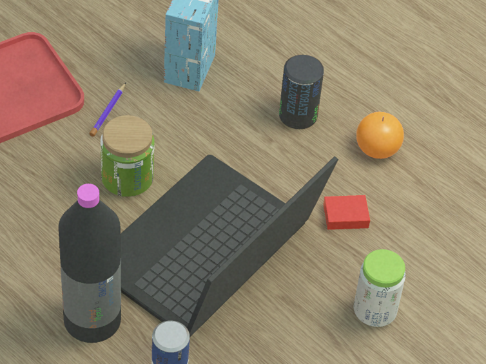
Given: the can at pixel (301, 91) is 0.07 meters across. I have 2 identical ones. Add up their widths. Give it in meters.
That comes to 0.14 meters.
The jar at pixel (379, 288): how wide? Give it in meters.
0.07 meters wide.
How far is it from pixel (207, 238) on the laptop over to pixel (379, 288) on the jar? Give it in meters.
It comes to 0.34 meters.
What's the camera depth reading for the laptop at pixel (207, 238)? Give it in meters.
It's 2.71 meters away.
